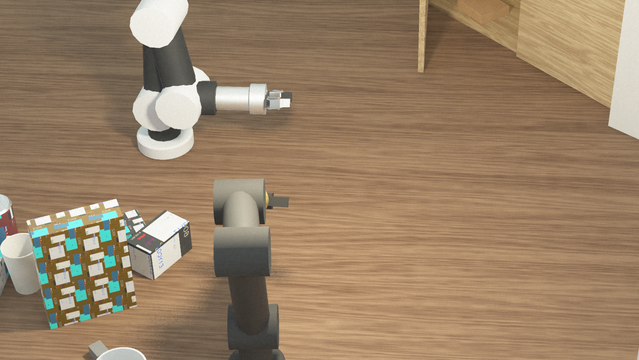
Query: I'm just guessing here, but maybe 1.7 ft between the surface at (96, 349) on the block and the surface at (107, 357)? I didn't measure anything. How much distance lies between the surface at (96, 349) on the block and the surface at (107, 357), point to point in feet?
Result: 1.4
